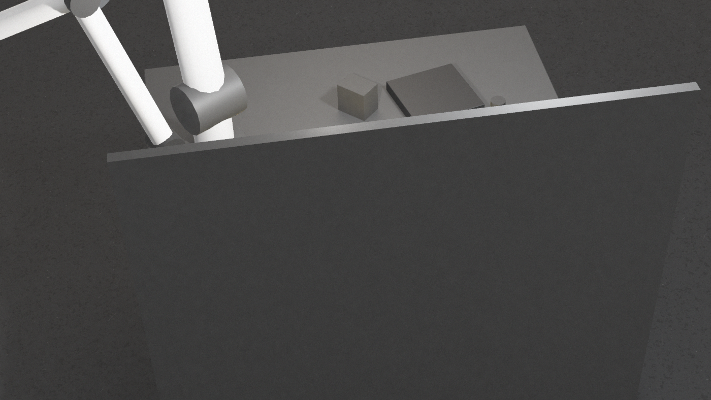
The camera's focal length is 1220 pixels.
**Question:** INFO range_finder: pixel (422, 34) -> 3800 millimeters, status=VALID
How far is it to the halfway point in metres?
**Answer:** Going by the figure you gave, it's 1.9 meters.

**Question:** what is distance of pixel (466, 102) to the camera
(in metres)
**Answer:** It's 2.52 meters away.

